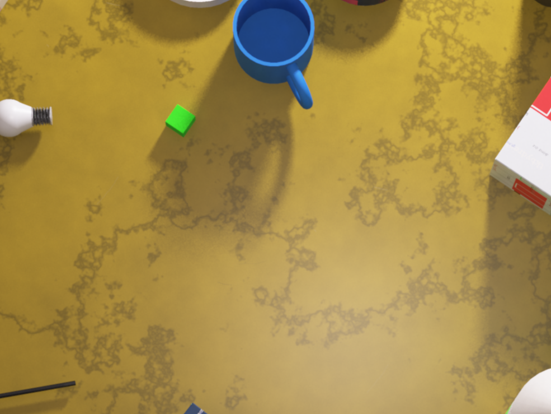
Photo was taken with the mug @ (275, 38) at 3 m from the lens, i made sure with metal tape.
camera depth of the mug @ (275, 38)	3 m
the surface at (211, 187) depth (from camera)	2.98 m
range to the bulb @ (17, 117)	2.96 m
